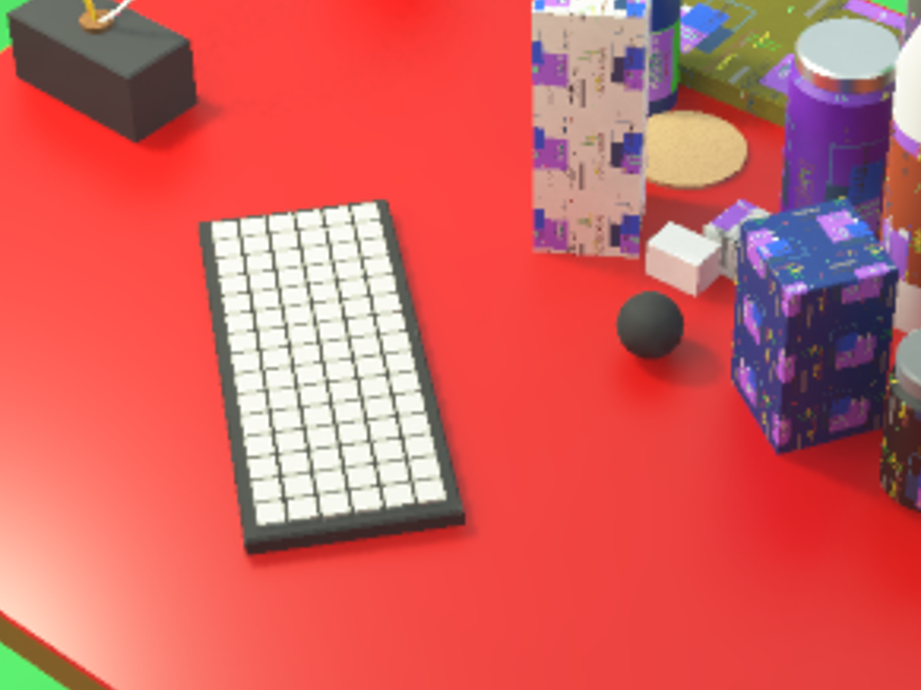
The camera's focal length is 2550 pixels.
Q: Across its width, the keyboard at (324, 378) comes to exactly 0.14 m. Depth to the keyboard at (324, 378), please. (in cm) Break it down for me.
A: True size = 14.0 cm (as stated)
Edges: (224, 389), (424, 360)
Apparent size = √((424 - 224)² + (389 - 360)²) = 202 px
Distance from the camera = focal length × true size / apparent size = 2550 × 14.0 / 202 = 176.7 cm
